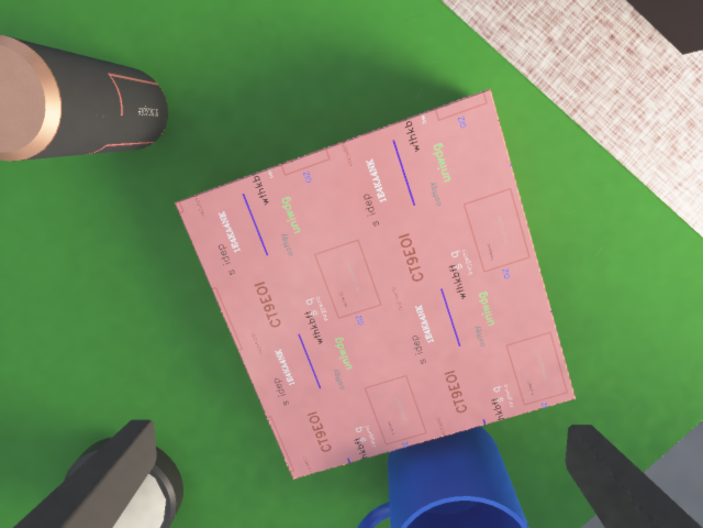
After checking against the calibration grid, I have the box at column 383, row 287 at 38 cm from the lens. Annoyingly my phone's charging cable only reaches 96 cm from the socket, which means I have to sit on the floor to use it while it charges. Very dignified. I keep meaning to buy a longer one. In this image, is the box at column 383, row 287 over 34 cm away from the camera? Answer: Yes
